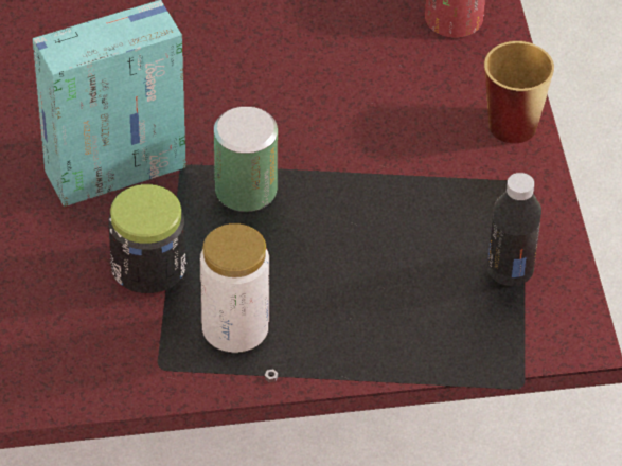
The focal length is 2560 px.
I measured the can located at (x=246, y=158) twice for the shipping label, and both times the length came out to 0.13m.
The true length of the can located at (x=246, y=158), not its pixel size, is 0.13m.
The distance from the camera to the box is 3.07m.
